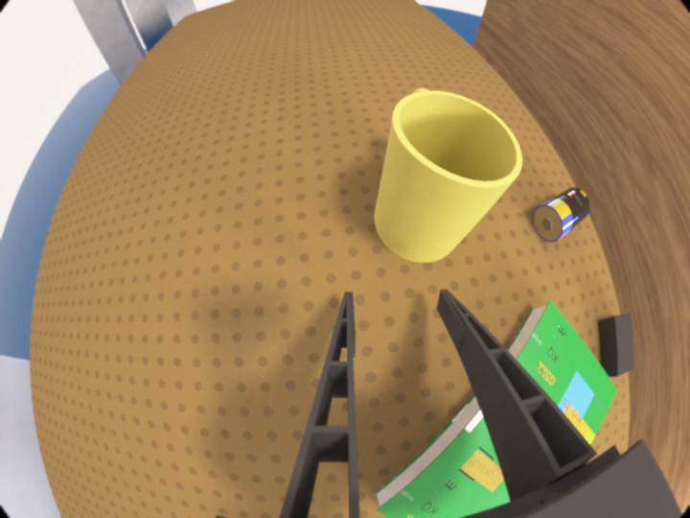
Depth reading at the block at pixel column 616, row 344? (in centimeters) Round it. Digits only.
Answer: 13
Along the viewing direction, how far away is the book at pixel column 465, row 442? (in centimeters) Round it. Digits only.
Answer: 12
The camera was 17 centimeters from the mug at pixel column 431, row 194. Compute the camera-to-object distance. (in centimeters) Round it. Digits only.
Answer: 17
